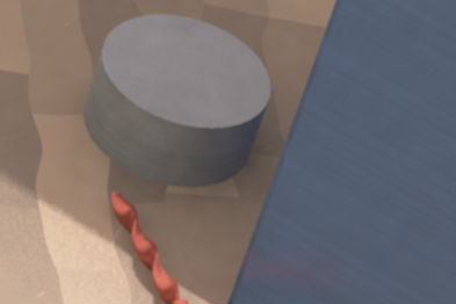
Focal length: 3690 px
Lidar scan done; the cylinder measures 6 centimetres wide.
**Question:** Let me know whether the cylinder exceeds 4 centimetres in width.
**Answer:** yes

